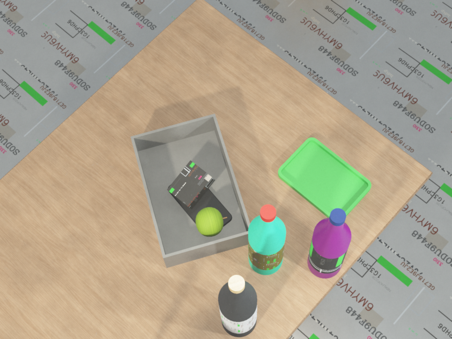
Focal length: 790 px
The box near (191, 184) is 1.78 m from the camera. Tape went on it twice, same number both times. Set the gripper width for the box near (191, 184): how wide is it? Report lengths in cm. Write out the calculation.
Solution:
Distance from the camera: about 178.0 cm (from the question)
Endpoints: (178, 174), (203, 194)
Size in the image = sqrt((203 - 178)^2 + (194 - 174)^2) = 32 px
Real size = distance from the camera * size in the image / focal length = 178.0 * 32 / 790 = 7.2 cm
